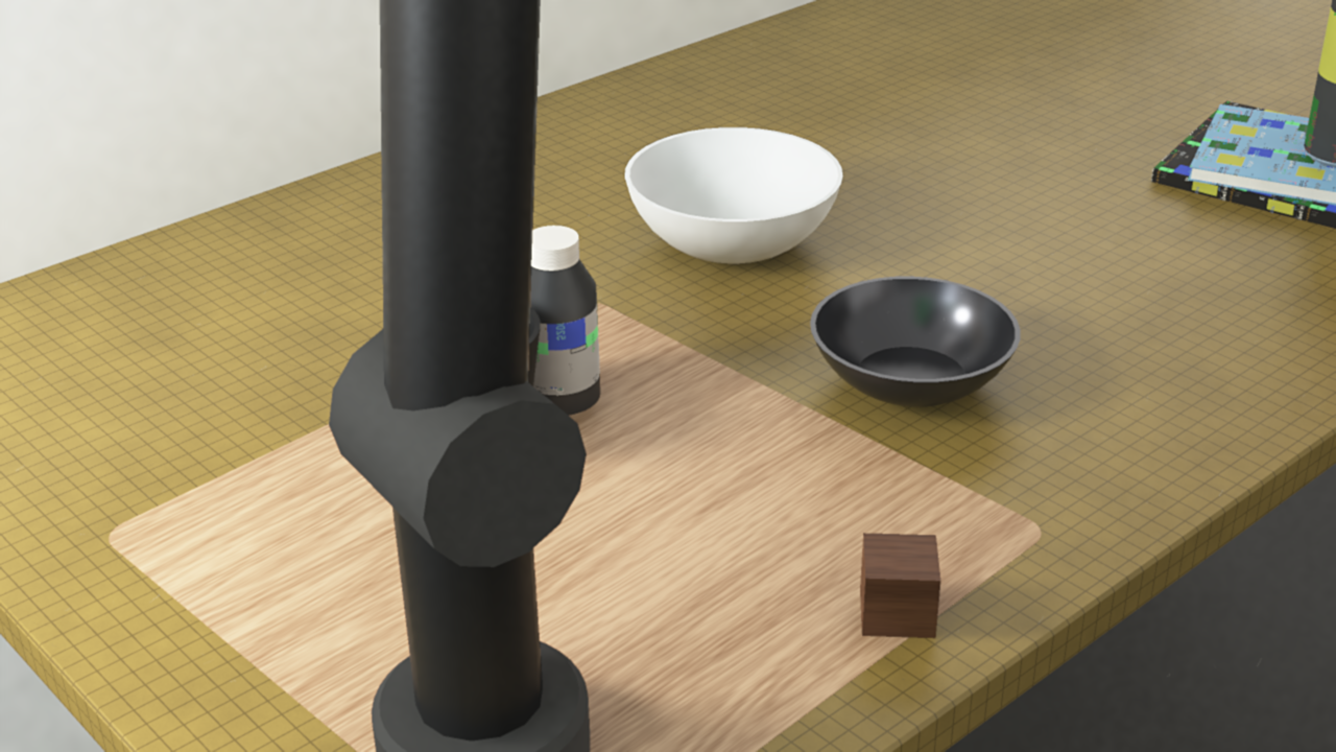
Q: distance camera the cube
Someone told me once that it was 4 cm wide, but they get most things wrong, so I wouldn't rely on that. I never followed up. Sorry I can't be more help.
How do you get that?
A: Real span: about 3.8 cm
Opposite edges: (860, 584), (939, 586)
Apparent span = sqrt((939 - 860)^2 + (586 - 584)^2) = 79 px
Focal length: about 1750 px
Depth = focal length * real span / apparent span = 1750 * 3.8 / 79 = 84.2 cm
